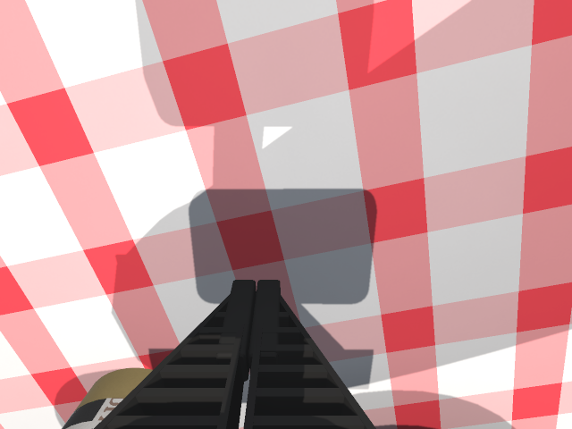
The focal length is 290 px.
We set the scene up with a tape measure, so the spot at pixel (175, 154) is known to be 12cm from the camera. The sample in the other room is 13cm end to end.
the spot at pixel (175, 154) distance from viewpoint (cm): 12
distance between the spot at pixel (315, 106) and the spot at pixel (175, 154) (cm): 6
